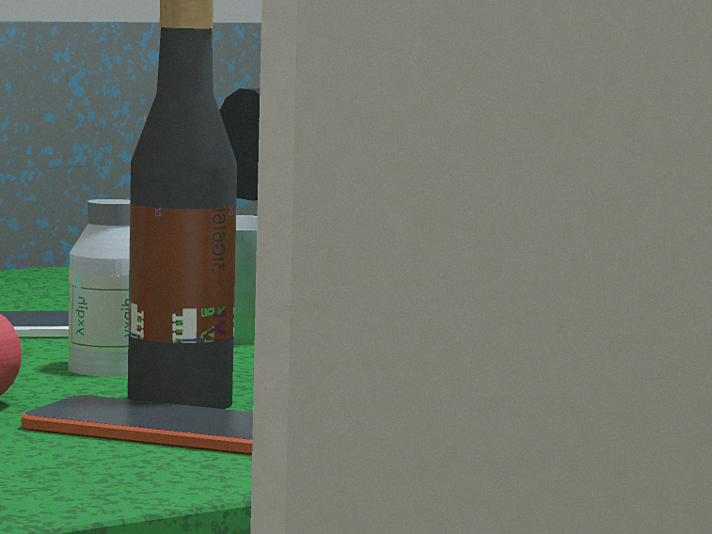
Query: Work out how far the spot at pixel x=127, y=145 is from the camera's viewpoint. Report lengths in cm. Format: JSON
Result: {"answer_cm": 192.9}
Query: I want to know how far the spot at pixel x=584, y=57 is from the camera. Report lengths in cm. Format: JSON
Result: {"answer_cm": 82.2}
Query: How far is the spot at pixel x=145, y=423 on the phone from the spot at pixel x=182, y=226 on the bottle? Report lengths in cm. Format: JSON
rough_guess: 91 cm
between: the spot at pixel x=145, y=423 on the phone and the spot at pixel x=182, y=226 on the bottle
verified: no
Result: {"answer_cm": 12.1}
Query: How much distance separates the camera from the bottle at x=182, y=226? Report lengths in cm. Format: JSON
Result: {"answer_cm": 127}
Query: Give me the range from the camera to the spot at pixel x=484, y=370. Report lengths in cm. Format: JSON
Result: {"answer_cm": 81.1}
